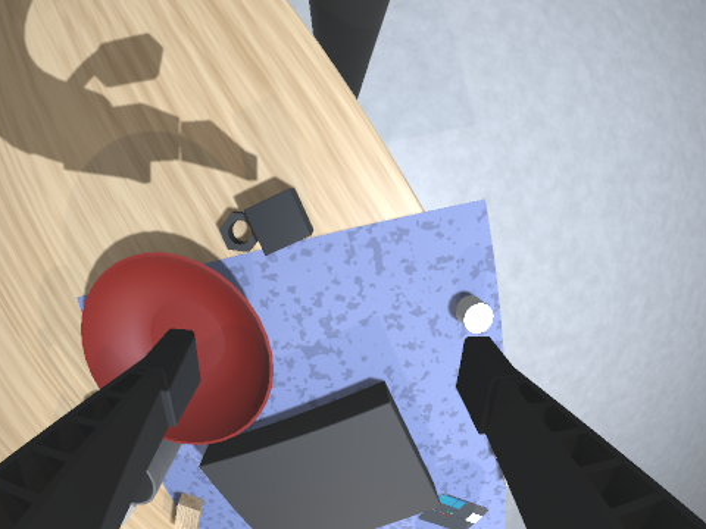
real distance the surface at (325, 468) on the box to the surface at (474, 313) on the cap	20.6 cm
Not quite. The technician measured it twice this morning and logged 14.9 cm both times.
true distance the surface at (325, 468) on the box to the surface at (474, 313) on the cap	14.9 cm
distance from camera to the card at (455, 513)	30.4 cm
